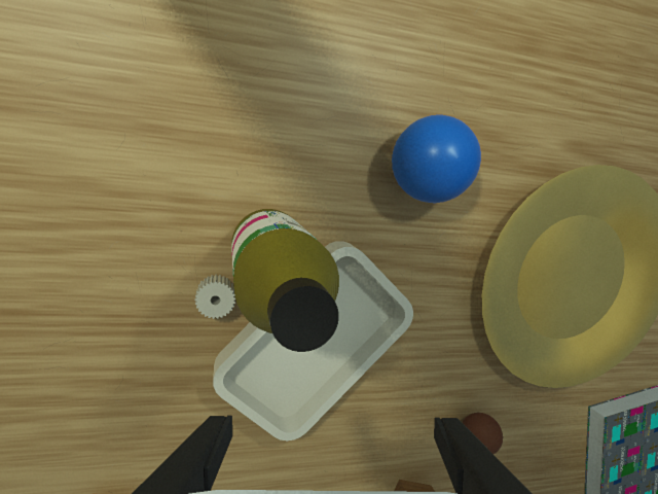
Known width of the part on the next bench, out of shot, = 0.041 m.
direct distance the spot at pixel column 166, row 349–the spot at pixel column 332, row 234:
0.165 m
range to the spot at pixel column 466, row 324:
0.39 m
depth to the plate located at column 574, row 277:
0.406 m
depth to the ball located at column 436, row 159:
0.279 m
